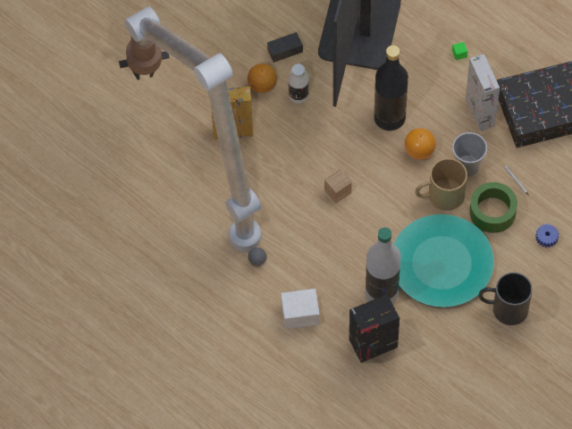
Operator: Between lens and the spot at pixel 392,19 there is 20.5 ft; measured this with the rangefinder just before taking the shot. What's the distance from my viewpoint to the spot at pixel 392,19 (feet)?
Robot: 20.5
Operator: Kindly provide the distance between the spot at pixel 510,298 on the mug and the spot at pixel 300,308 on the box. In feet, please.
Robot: 1.7
